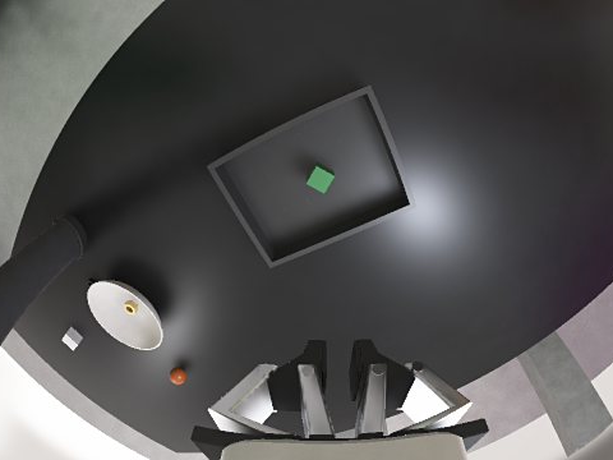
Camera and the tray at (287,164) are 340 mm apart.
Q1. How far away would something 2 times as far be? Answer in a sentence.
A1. It works out to 680 mm.

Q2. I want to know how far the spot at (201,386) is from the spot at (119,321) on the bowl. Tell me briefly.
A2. 258 mm

